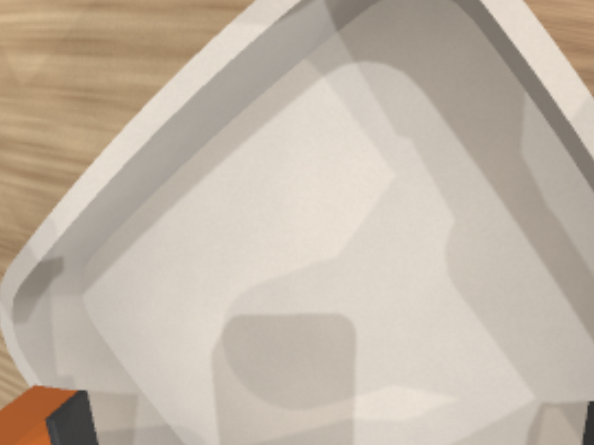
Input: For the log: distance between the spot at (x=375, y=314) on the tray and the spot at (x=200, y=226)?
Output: 48 millimeters.
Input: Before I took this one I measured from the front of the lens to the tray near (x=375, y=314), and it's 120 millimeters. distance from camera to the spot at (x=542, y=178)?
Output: 102 millimeters.
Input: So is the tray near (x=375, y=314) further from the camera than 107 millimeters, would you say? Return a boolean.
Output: True
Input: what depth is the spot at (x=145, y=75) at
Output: 133 millimeters.
